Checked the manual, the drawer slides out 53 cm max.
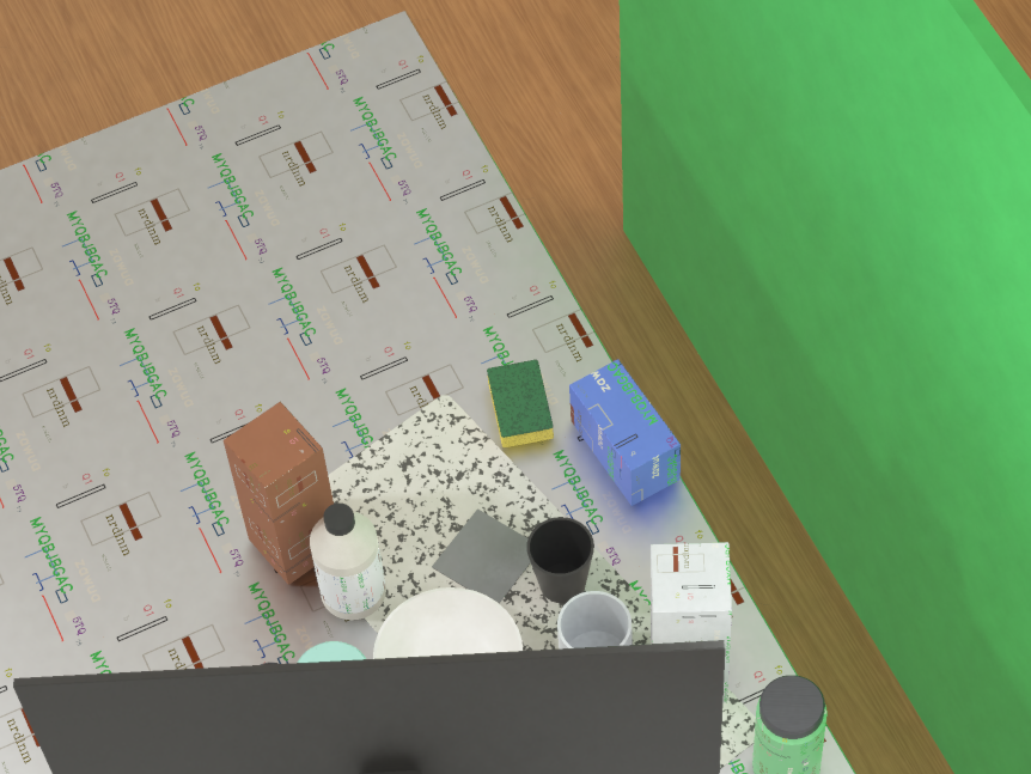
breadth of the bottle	7 cm.
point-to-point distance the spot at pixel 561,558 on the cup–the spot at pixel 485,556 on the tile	8 cm.
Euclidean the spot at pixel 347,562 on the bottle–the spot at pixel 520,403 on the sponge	30 cm.
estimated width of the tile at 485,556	8 cm.
